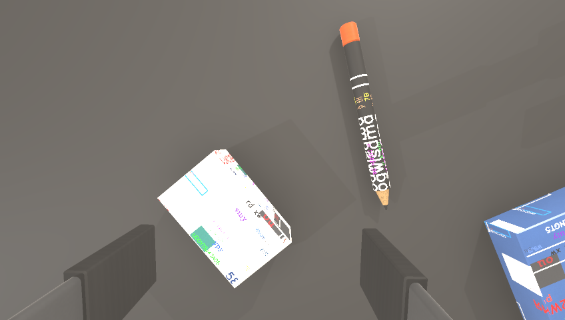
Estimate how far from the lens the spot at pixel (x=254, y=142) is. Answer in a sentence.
Measured from the camera, the spot at pixel (x=254, y=142) is 20 cm away.
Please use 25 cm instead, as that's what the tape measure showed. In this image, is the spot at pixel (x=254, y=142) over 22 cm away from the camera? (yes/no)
yes
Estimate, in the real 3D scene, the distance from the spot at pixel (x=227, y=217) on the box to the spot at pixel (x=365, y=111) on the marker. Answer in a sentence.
The 3D distance between the spot at pixel (x=227, y=217) on the box and the spot at pixel (x=365, y=111) on the marker comes to 15 cm.
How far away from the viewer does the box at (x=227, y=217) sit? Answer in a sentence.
Along the camera's viewing axis, the box at (x=227, y=217) is 21 cm out.
